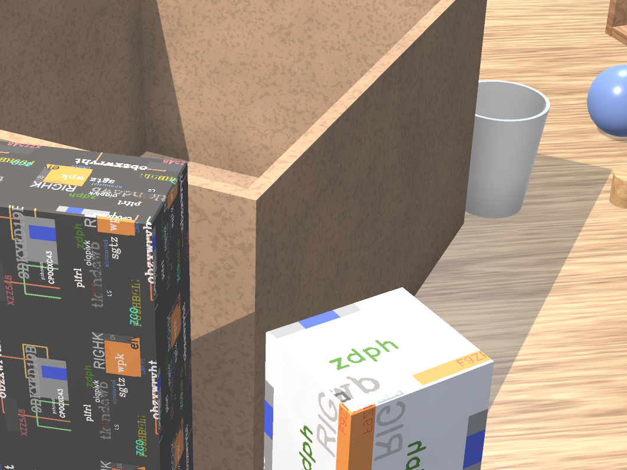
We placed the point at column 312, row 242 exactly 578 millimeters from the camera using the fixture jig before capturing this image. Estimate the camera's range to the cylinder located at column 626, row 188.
861 millimeters.
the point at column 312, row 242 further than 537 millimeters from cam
Yes.
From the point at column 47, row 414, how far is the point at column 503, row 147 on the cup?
413 millimeters.
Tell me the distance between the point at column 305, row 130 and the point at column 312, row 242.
283 millimeters.
